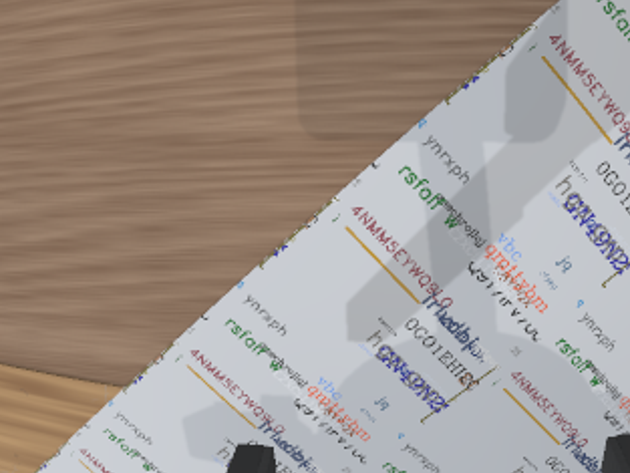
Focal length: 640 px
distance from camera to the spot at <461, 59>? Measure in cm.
14.5cm
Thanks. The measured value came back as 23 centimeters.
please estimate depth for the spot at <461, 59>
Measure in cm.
23cm
